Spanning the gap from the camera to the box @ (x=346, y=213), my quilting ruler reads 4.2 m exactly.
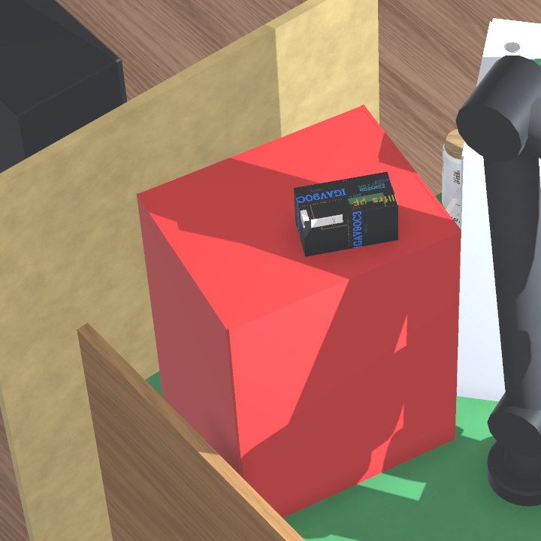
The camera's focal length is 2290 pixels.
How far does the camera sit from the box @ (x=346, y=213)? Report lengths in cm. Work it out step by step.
Distance = 420.0 cm (your figure)
So the depth is 420.0 cm.
